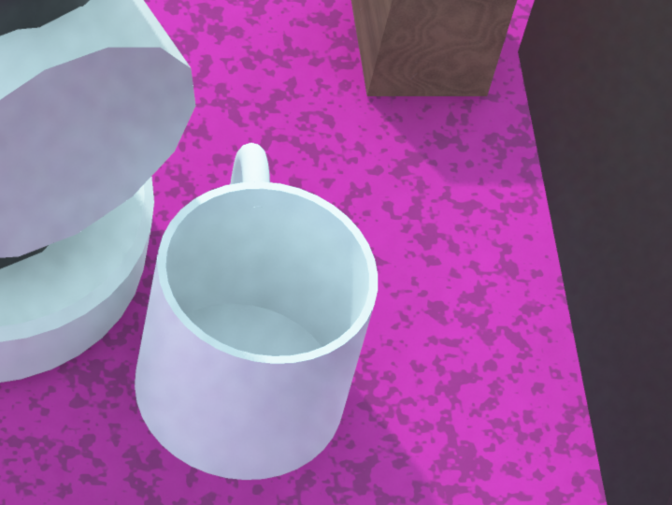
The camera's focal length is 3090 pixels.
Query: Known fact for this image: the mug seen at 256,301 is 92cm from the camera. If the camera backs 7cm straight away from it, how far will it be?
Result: 99cm
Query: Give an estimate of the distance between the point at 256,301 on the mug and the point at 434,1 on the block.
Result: 10.9cm
